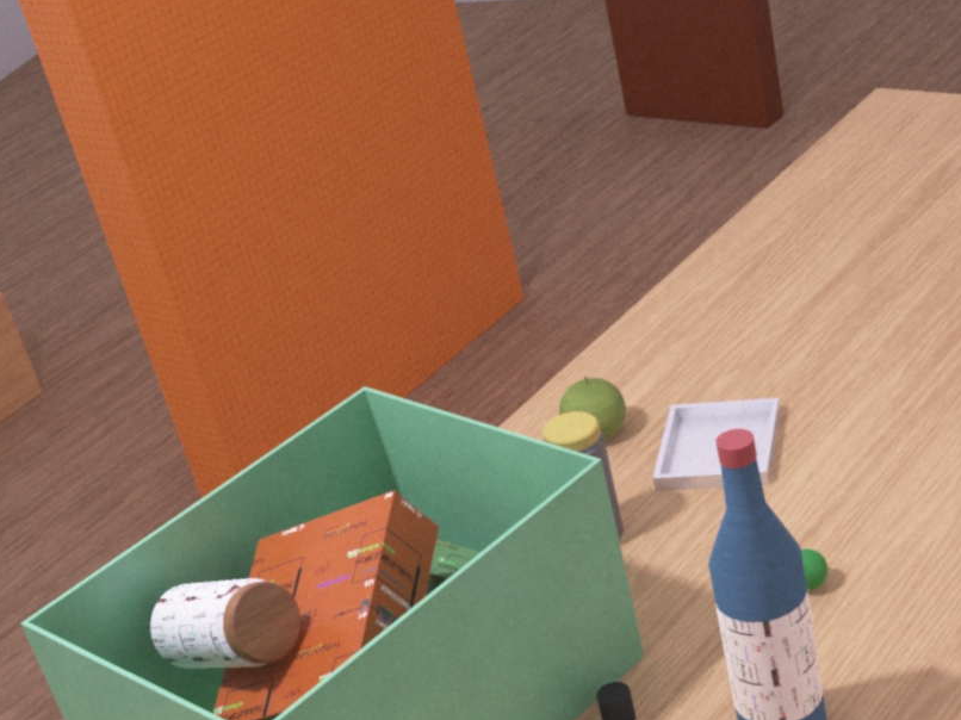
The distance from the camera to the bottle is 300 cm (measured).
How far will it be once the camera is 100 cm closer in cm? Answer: 200 cm.
